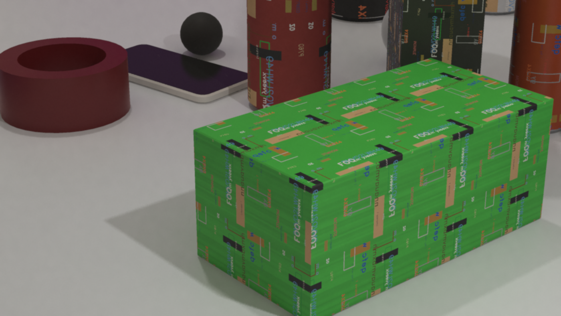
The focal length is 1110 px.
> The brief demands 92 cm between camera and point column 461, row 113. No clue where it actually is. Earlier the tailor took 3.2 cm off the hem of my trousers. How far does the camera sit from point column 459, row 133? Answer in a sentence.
Point column 459, row 133 sits 68.8 cm from the camera.
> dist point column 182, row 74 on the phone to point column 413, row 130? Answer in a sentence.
In the real scene, point column 182, row 74 on the phone and point column 413, row 130 are separated by 39 cm, point to point.
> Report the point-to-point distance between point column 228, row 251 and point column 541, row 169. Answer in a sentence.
A string stretched from point column 228, row 251 to point column 541, row 169 would measure 22.7 cm.
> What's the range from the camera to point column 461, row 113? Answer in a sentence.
Point column 461, row 113 has a depth from the camera of 71.8 cm.
